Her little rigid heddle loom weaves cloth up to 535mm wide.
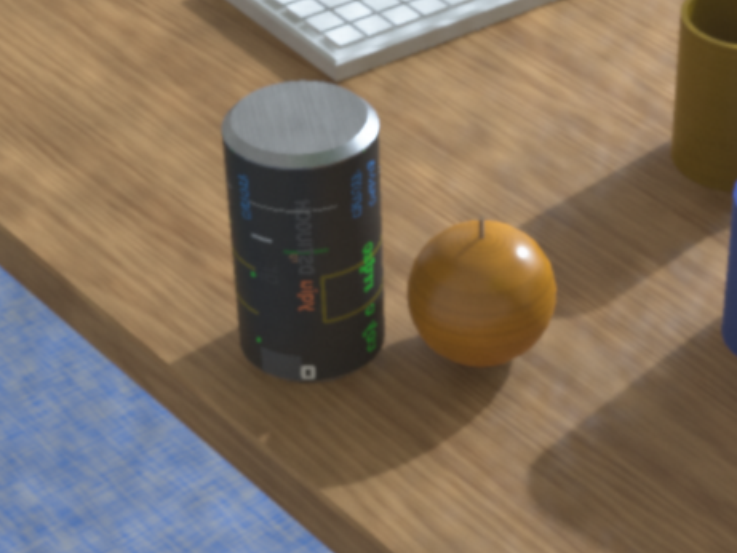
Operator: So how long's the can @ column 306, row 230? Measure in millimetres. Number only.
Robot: 133
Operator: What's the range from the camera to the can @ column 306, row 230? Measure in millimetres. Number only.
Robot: 866
